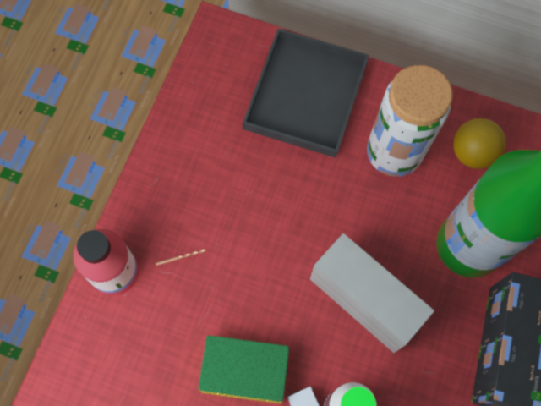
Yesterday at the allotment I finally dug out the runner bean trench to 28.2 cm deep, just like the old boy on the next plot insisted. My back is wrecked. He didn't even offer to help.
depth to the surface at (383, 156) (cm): 80.2
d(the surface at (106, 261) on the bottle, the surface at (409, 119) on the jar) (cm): 32.3
